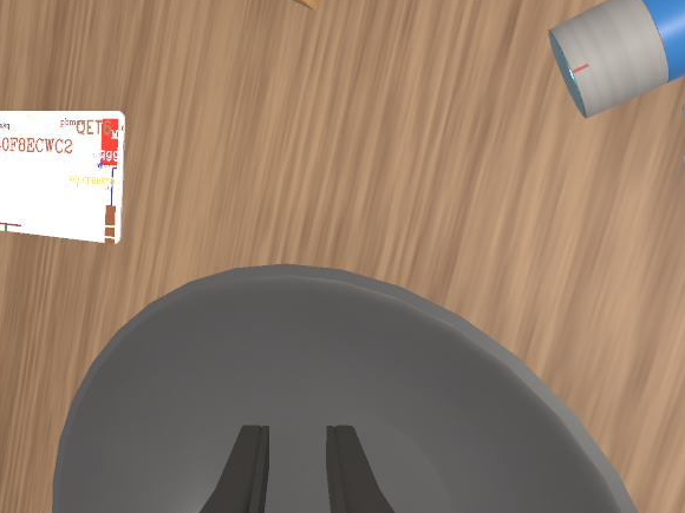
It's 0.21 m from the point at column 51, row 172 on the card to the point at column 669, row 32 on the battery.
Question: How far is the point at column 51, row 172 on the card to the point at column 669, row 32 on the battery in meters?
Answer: 0.21

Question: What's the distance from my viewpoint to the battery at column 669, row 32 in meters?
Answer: 0.132

